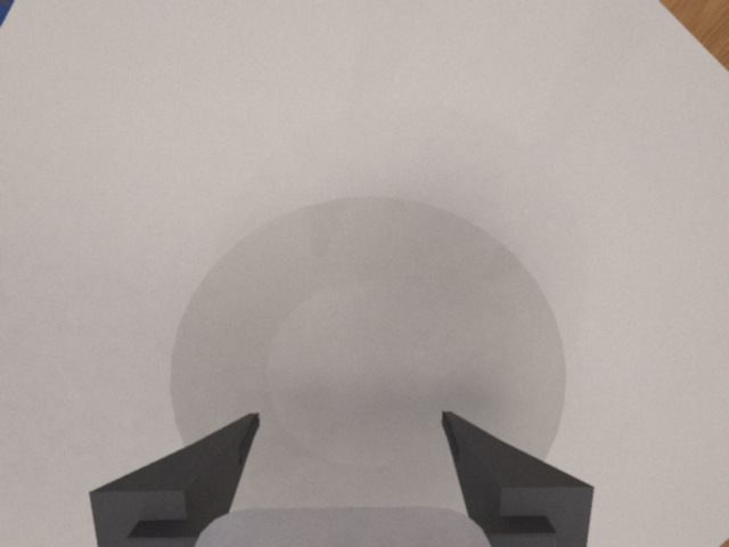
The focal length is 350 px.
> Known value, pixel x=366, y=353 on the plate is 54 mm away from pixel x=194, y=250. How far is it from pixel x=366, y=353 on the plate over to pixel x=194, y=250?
I'll go with the given 54 mm.
